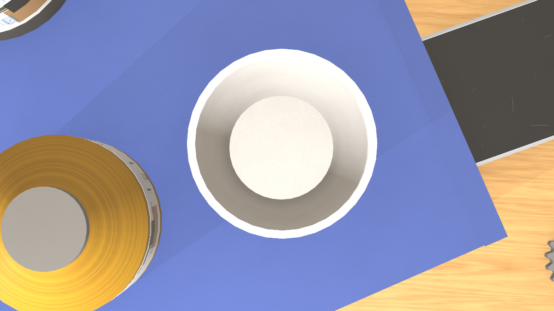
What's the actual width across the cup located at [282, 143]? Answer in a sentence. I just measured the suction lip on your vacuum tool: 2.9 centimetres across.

The width across the cup located at [282, 143] works out to 7 centimetres.

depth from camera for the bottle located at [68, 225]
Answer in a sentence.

The z-distance from the camera to the bottle located at [68, 225] is 78.5 centimetres.

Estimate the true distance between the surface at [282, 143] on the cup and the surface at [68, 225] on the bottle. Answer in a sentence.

Going straight from the surface at [282, 143] on the cup to the surface at [68, 225] on the bottle covers 16.3 centimetres.

